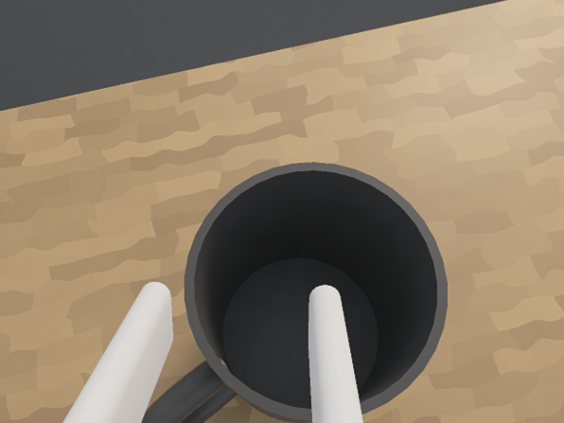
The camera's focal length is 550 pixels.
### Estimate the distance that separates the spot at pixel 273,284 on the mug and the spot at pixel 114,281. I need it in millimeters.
77 mm

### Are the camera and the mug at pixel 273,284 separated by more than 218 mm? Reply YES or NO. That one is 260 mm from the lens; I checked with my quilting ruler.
YES

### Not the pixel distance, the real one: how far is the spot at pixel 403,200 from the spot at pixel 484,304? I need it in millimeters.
118 mm

